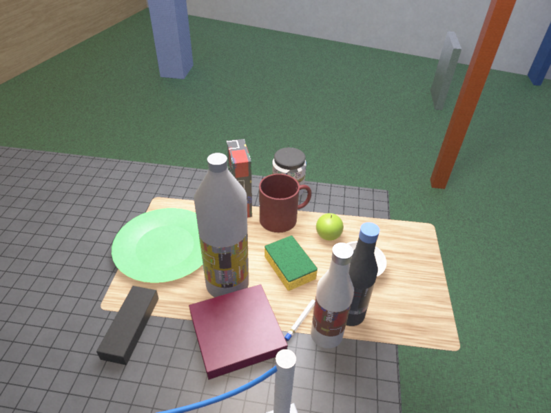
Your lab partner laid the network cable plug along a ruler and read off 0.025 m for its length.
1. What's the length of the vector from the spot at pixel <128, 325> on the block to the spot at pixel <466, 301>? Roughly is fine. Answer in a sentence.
Going straight from the spot at pixel <128, 325> on the block to the spot at pixel <466, 301> covers 1.4 m.
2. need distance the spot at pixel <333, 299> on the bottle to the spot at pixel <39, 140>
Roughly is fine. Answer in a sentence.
The segment joining the spot at pixel <333, 299> on the bottle and the spot at pixel <39, 140> has a length of 2.34 m.
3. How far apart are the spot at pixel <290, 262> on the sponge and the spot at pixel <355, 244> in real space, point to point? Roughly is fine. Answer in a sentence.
Measured point to point, the spot at pixel <290, 262> on the sponge and the spot at pixel <355, 244> are 0.16 m apart.
